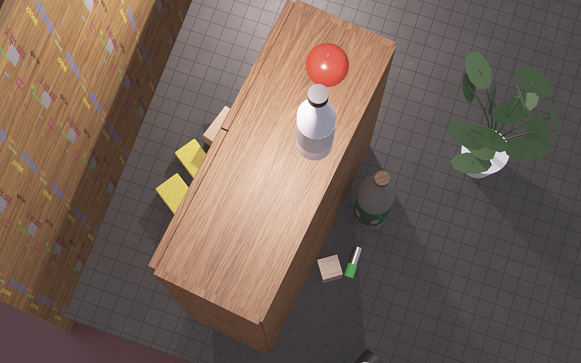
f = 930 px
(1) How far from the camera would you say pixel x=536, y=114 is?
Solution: 1.94 m
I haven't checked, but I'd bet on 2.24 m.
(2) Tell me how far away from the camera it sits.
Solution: 1.94 m
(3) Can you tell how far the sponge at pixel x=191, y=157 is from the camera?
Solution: 2.11 m
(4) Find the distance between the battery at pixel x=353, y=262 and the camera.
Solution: 2.05 m
